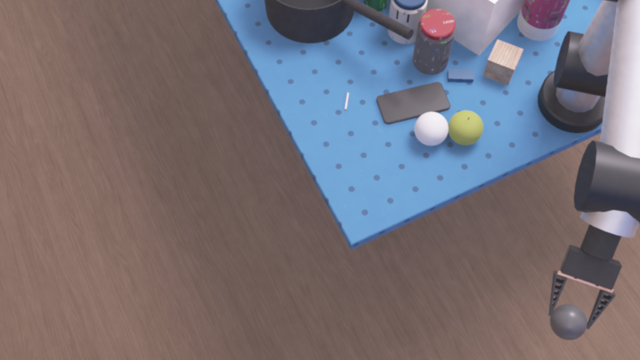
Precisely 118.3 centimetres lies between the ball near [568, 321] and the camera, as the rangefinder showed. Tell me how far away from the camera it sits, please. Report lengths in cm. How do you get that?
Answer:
Depth ≈ 118.3 cm (from the question)
No estimate is needed, so the answer is 118.3 cm.
